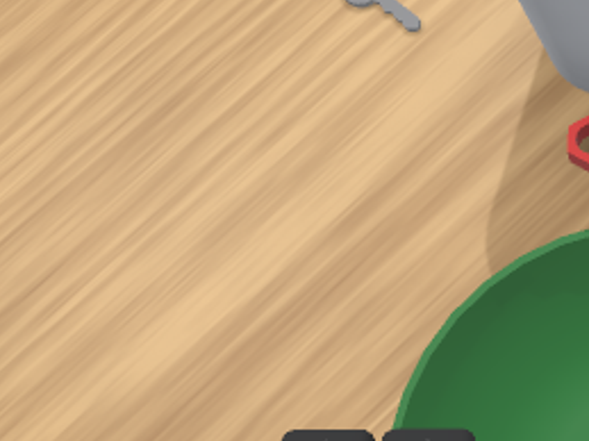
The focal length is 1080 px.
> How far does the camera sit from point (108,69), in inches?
20.2
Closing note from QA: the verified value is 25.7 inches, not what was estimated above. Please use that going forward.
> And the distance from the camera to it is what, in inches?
25.7
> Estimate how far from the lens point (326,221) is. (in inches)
22.3
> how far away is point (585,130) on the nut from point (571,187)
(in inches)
1.2
